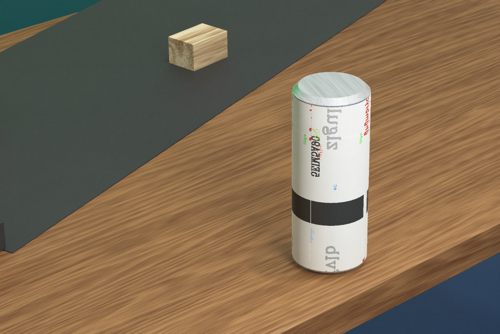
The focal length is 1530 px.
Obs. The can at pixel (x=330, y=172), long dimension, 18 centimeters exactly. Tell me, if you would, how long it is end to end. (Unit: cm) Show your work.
Real span = 18.0 cm, as given
So the length is 18.0 cm.
